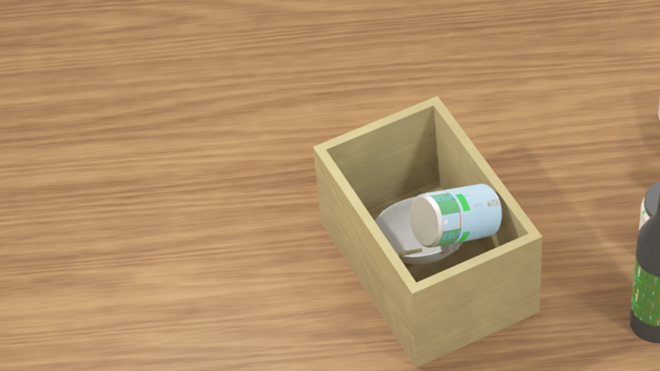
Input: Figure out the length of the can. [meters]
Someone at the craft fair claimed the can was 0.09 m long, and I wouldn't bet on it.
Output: 0.13 m
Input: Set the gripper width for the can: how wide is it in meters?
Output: 0.07 m
